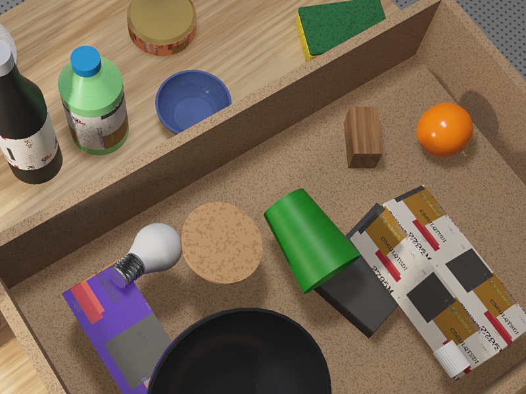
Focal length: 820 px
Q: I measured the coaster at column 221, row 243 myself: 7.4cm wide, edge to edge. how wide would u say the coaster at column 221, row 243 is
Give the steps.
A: Real size ≈ 7.4 cm, as given
There's nothing to calculate: the width is 7.4 cm.
